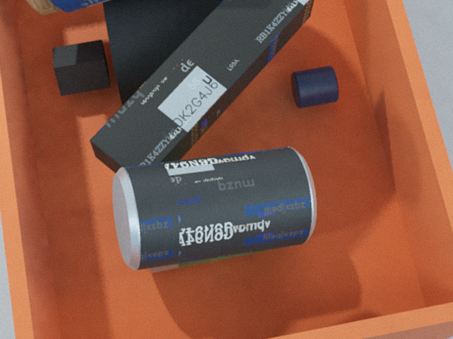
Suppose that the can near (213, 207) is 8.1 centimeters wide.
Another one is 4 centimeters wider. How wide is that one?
12.1 centimeters
